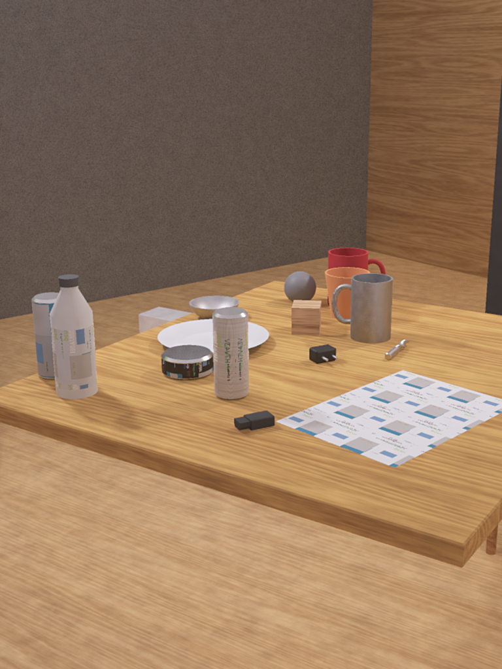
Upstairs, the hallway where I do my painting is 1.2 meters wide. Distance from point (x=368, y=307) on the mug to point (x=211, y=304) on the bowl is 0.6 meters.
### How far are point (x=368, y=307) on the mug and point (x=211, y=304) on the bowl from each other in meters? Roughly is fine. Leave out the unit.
0.6

